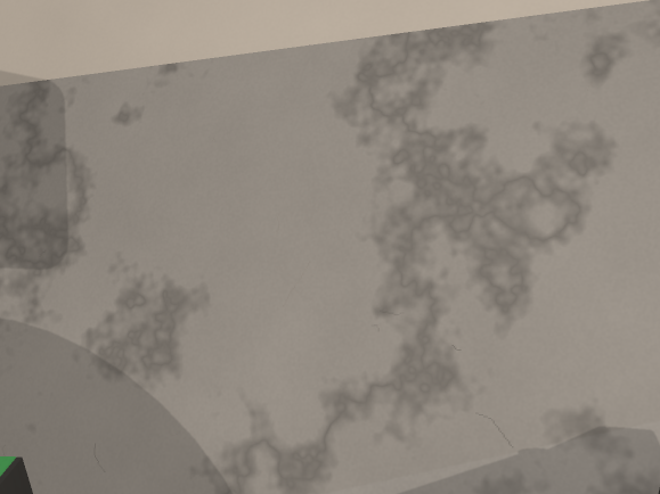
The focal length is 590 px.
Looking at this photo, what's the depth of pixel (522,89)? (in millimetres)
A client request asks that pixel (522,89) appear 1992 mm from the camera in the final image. 121
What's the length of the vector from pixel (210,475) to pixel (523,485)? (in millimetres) 64
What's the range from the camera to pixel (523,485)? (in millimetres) 105
